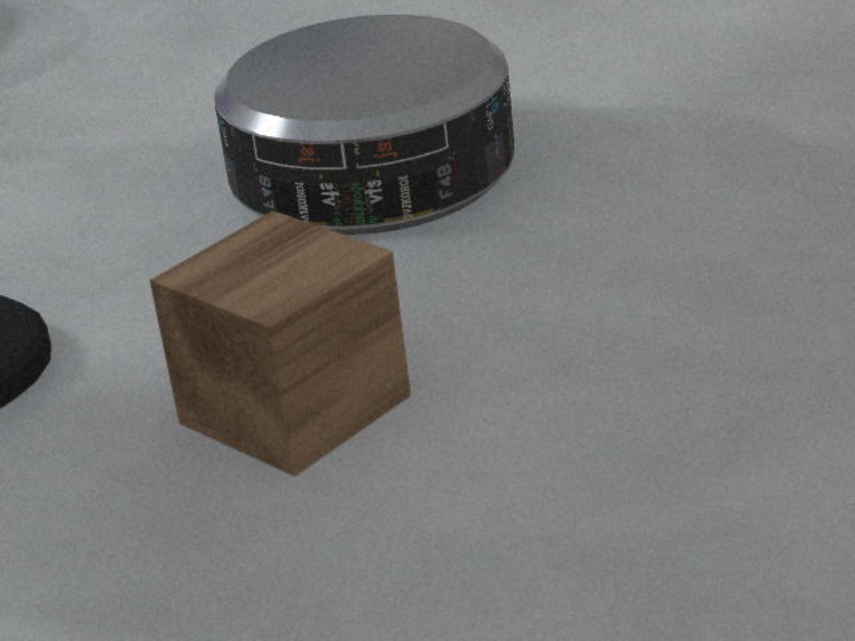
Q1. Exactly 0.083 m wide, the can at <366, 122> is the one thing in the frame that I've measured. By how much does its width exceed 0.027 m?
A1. Going by the figure you gave, it's 0.056 m.

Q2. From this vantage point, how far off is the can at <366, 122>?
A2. 0.492 m from the camera.

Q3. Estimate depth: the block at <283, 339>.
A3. The camera is 0.397 m from the block at <283, 339>.

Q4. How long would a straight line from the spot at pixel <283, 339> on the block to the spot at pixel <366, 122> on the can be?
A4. I get 0.113 m.

